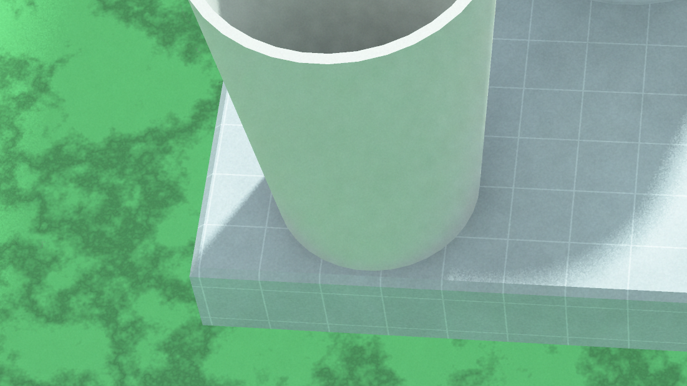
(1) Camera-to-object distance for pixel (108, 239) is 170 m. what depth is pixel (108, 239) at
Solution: It looks closer to 169.1 cm, so I'd double-check that 170 m.
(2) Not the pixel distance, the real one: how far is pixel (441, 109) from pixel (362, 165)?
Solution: 2.6 cm
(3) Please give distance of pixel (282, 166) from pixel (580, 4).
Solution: 12.5 cm
